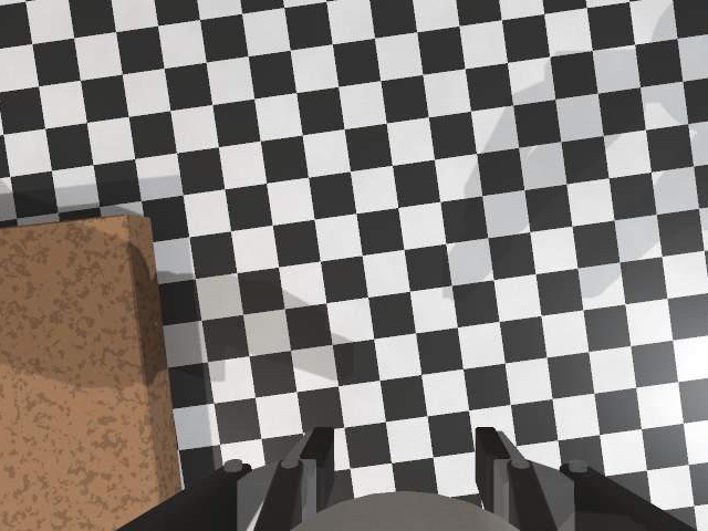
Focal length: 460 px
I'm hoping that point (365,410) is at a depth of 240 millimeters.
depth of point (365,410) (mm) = 214
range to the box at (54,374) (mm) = 206
